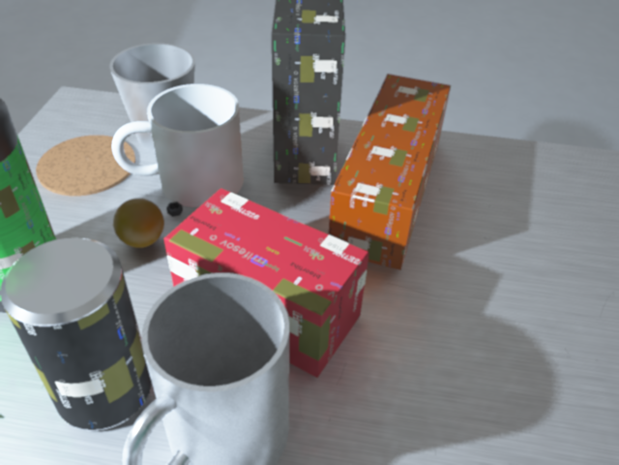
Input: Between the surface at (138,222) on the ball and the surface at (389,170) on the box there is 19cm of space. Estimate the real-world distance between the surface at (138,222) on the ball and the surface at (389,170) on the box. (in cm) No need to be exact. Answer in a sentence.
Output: You said it's 19cm.
